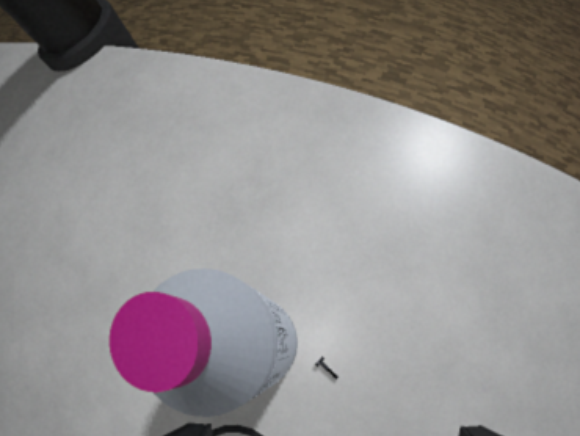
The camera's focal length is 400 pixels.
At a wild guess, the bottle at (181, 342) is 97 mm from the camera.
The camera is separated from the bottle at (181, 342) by 106 mm.
